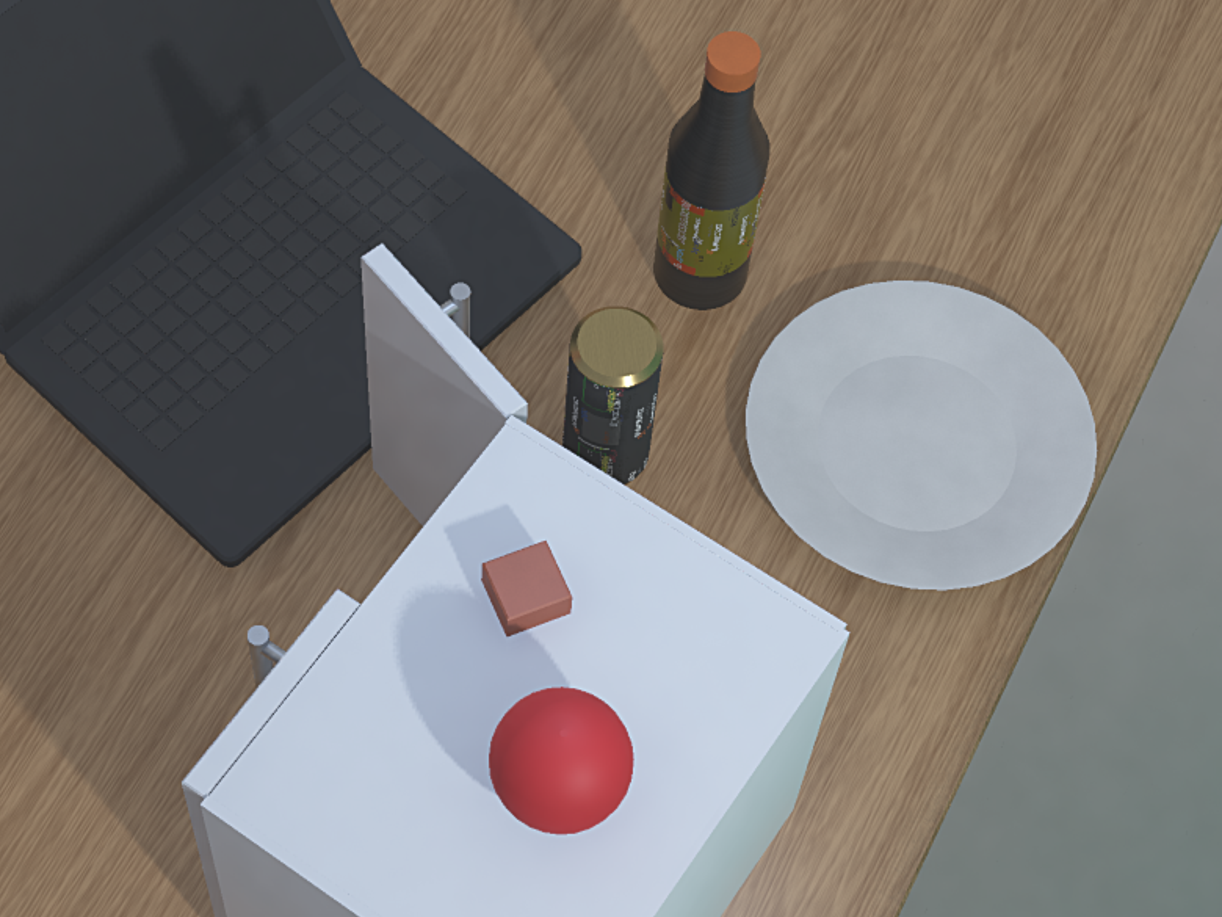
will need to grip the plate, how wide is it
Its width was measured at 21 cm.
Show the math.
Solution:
Real size ≈ 21.0 cm (given)
So the width is 21.0 cm.
